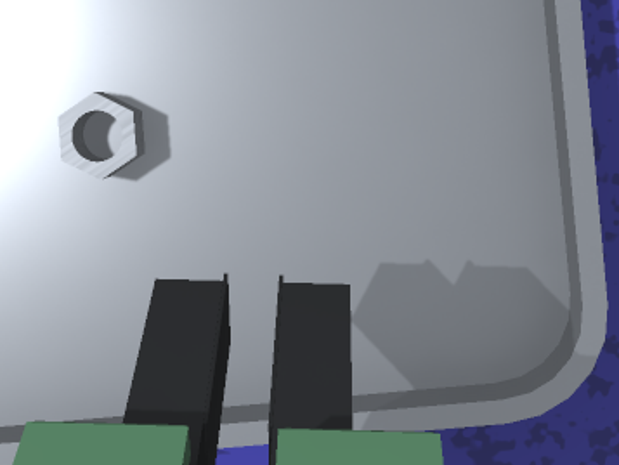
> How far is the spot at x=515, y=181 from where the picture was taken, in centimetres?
20.5 centimeters
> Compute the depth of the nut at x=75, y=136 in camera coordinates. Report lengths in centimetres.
20.3 centimeters
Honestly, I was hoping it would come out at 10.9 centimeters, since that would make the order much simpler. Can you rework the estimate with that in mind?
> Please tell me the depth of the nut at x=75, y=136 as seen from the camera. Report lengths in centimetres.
20.3 centimeters
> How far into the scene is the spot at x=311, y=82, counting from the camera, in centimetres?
20.5 centimeters
